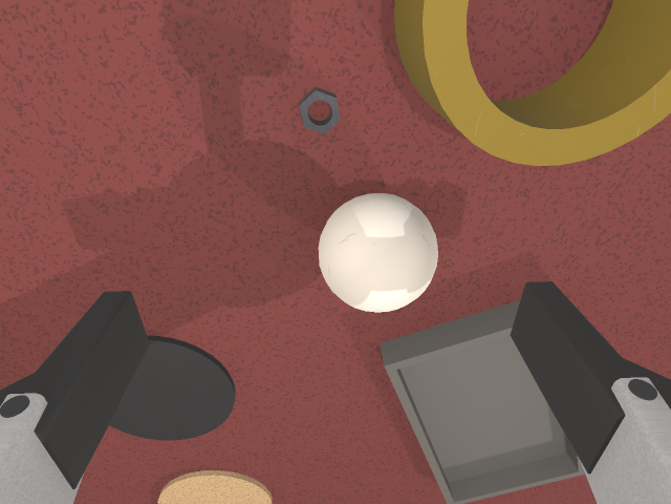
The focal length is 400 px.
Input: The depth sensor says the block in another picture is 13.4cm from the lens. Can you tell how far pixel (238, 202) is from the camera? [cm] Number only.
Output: 20.1
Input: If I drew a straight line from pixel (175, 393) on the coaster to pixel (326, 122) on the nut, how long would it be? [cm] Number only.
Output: 20.1
